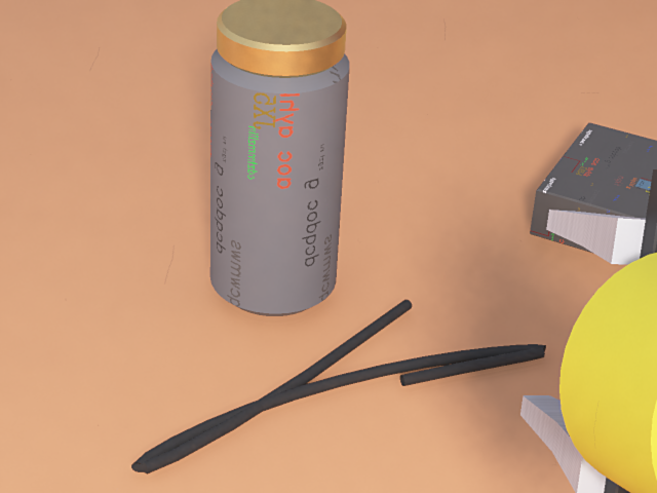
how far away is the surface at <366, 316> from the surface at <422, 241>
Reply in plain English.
Straight-line distance, the surface at <422, 241> to the surface at <366, 316>: 2.9 inches.

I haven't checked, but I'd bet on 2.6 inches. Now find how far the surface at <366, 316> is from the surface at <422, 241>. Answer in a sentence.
A string stretched from the surface at <422, 241> to the surface at <366, 316> would measure 2.9 inches.

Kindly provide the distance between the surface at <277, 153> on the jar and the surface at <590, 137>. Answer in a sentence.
Measured in 3D, the distance from the surface at <277, 153> on the jar to the surface at <590, 137> is 9 inches.

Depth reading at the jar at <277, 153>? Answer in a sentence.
Seen from the camera, the jar at <277, 153> lies at a depth of 23.6 inches.

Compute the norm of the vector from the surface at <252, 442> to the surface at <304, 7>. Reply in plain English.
Straight-line distance, the surface at <252, 442> to the surface at <304, 7>: 7.4 inches.

